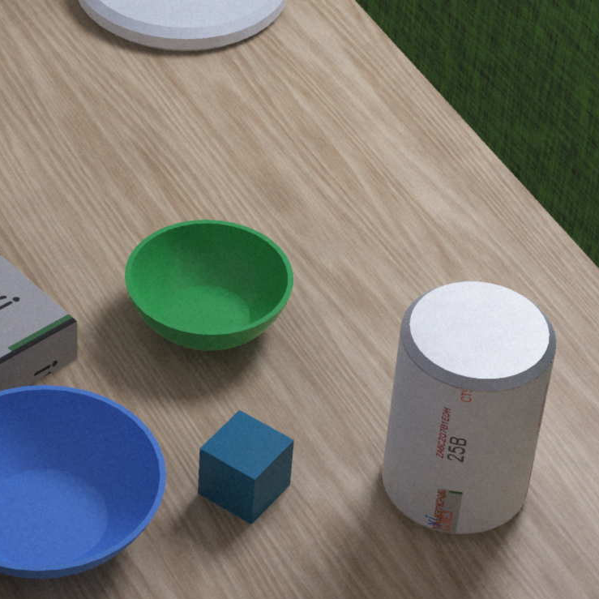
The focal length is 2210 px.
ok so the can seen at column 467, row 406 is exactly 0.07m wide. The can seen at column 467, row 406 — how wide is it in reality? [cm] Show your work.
Actual span: about 7.0 cm (given)
Answer: 7.0 cm
